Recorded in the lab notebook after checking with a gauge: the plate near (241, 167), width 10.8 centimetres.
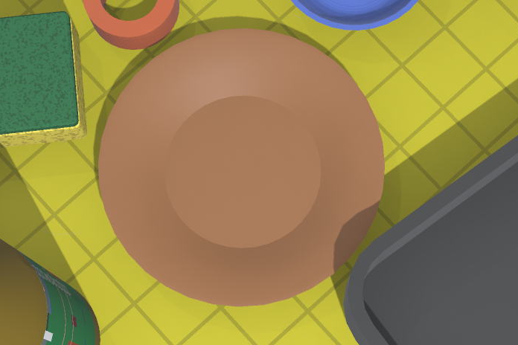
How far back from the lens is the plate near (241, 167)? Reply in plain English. It's 41.7 centimetres away.
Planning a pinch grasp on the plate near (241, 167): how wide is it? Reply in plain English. 10.8 centimetres
